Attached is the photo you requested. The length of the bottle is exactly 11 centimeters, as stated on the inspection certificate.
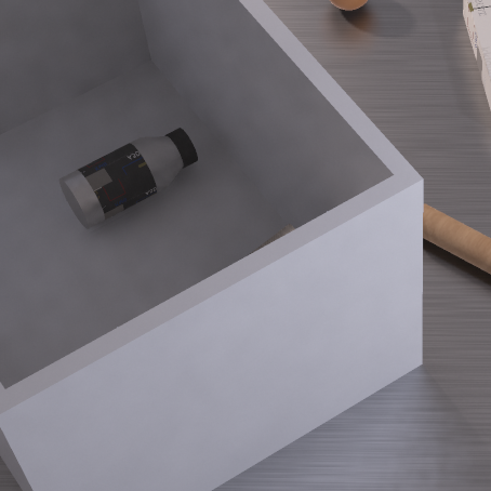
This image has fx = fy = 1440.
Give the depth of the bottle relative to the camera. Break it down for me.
True size ≈ 11.0 cm (as stated)
Opposite edges: (70, 205), (191, 142)
Apparent size = sqrt((191 - 70)^2 + (205 - 142)^2) = 136 px
Distance = focal length * true size / apparent size = 1440 * 11.0 / 136 = 116.5 cm
